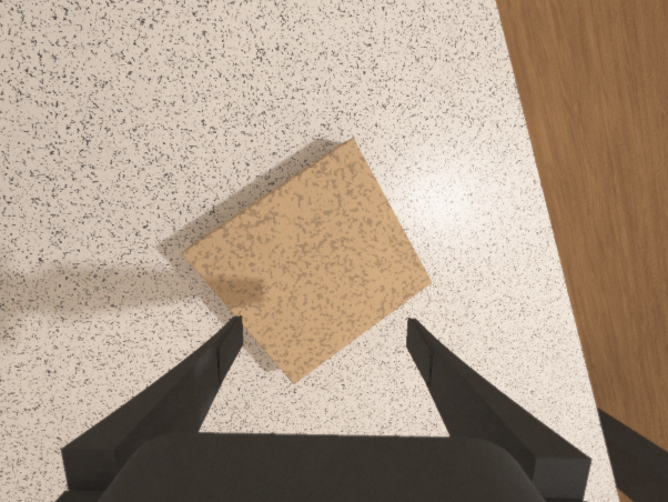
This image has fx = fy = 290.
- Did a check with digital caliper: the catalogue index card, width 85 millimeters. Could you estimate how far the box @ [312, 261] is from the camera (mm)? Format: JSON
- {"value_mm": 213}
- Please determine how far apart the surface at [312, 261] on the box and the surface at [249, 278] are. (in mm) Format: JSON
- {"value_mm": 47}
